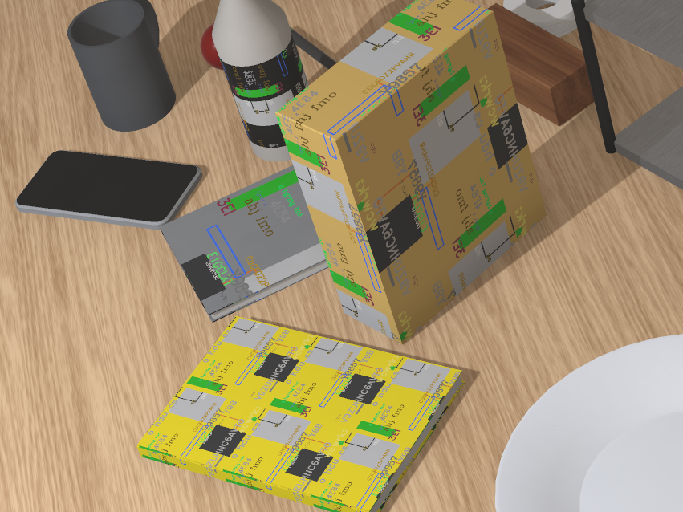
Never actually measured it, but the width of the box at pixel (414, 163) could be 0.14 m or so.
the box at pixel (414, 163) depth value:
1.58 m.
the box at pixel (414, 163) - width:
0.17 m.
